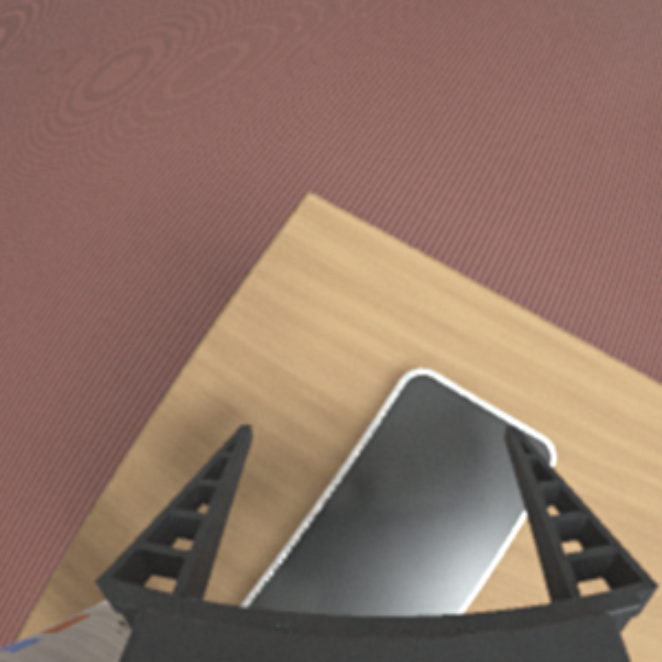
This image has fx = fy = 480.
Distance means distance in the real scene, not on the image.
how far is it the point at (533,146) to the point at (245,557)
1.239 m.

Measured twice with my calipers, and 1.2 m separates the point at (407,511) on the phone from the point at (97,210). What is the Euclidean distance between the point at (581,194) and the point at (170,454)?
1.165 m.

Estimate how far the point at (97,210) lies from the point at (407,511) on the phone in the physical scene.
1.2 m.

